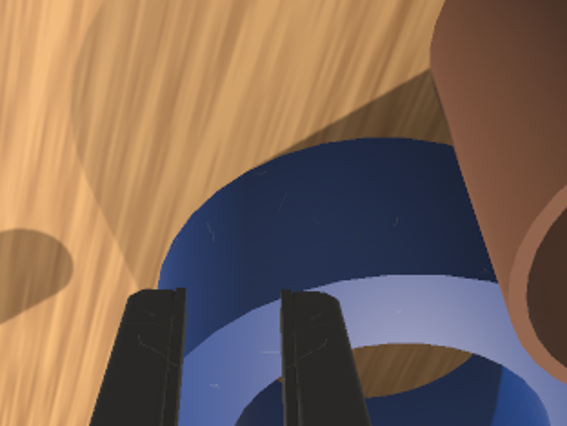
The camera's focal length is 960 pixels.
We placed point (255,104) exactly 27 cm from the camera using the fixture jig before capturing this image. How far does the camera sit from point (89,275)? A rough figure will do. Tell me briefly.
That's 31 cm.
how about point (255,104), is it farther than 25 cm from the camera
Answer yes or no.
yes
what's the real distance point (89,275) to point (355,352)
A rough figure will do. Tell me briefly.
It comes to 10 cm.
